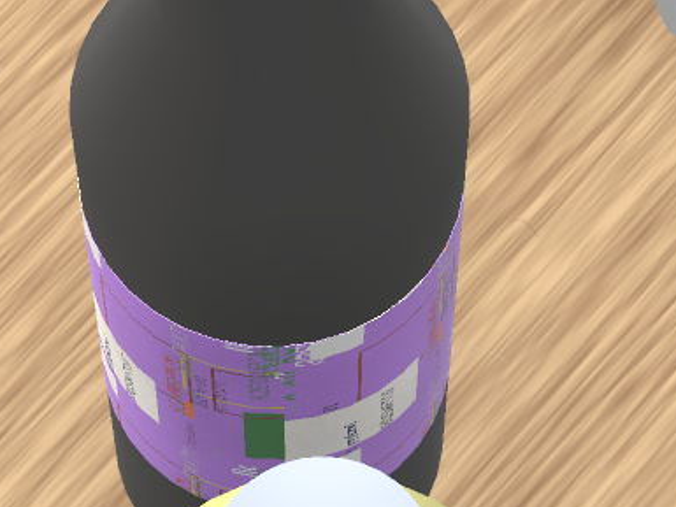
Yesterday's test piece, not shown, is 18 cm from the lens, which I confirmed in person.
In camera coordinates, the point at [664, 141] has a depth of 71.9 cm.
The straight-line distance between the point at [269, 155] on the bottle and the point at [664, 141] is 19.6 cm.
